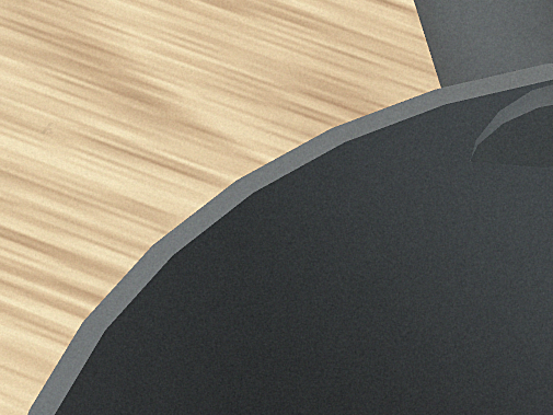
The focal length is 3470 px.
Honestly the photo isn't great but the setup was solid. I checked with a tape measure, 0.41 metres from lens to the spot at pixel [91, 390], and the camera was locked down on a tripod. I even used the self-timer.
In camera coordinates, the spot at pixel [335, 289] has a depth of 0.448 metres.
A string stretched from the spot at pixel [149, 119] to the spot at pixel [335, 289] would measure 0.132 metres.
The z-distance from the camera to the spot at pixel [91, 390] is 0.41 metres.
